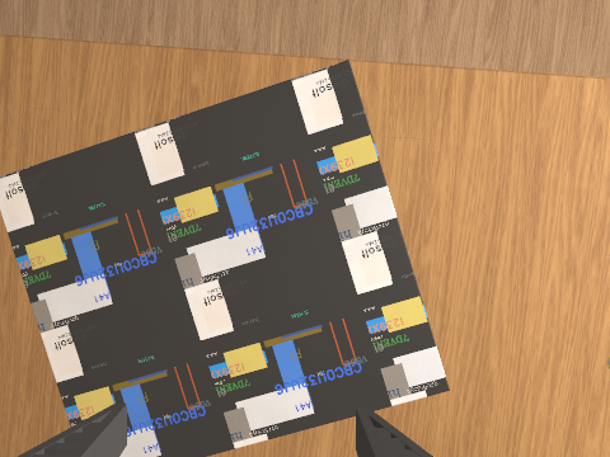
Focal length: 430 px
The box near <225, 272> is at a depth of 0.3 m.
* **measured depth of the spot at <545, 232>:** 0.41 m
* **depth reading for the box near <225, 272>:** 0.3 m
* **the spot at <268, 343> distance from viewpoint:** 0.3 m
